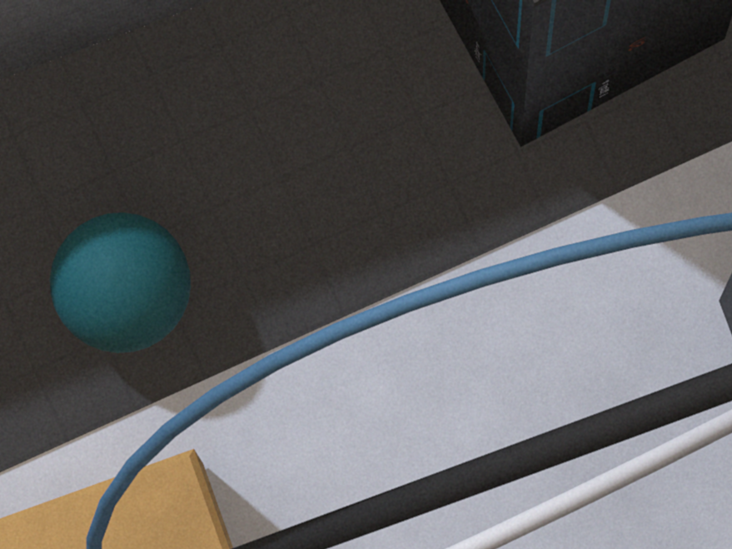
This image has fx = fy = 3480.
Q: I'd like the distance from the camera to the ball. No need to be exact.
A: about 104 centimeters
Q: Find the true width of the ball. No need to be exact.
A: about 4 centimeters
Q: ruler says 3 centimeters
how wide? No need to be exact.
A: 3 centimeters
